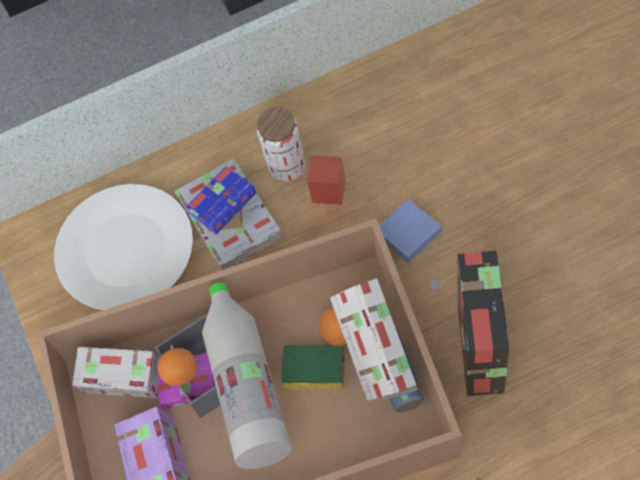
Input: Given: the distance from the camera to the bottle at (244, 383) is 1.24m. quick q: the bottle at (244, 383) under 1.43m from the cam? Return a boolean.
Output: True
